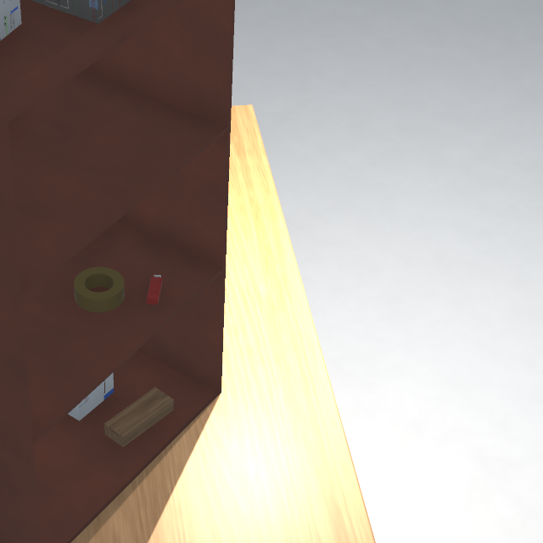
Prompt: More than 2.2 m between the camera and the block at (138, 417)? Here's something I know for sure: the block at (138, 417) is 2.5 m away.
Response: Yes

